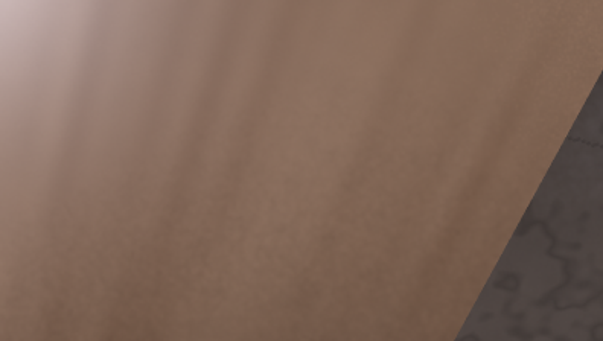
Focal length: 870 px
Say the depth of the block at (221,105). 5.1 cm
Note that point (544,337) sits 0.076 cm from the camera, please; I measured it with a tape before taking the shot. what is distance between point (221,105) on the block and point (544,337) 7 cm
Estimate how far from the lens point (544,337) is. That 0.076 cm doesn't fit this picture. I'd estimate 10.6 cm.
